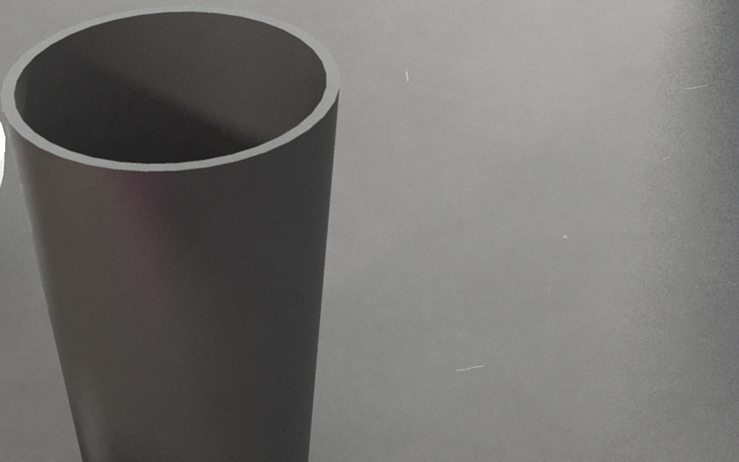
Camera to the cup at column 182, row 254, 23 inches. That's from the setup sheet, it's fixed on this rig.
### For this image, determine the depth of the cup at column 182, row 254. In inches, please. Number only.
23

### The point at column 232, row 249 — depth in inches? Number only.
23.1

